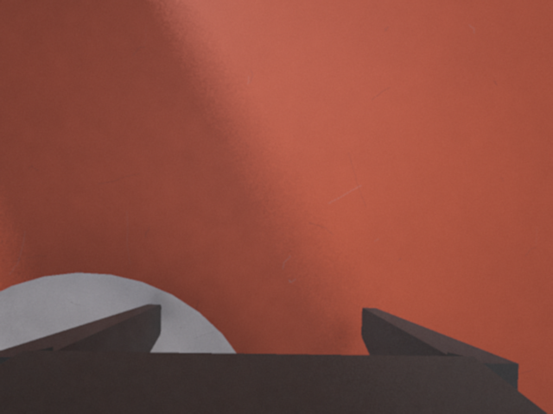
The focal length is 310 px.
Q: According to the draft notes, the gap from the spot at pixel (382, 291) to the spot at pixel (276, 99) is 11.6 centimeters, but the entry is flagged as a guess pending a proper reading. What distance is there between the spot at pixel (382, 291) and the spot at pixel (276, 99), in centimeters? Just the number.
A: 10.5
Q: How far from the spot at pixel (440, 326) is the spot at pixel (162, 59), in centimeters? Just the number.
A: 18.3
